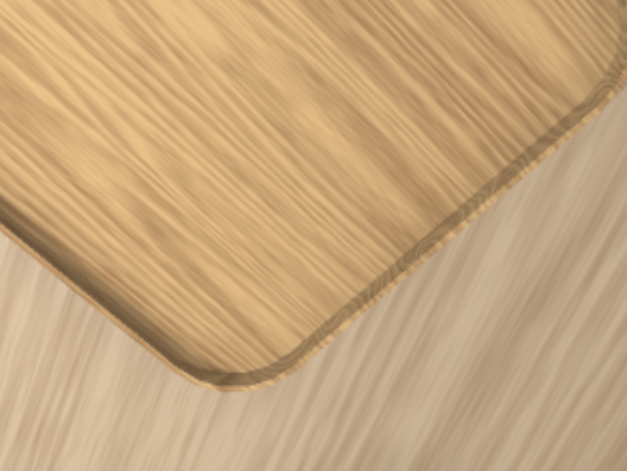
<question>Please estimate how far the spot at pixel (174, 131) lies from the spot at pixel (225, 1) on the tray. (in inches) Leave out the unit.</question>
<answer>2.6</answer>
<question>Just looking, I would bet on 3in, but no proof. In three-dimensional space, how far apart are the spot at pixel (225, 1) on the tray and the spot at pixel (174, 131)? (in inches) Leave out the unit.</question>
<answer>2.6</answer>
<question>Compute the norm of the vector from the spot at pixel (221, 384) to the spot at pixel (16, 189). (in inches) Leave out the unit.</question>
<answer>5.8</answer>
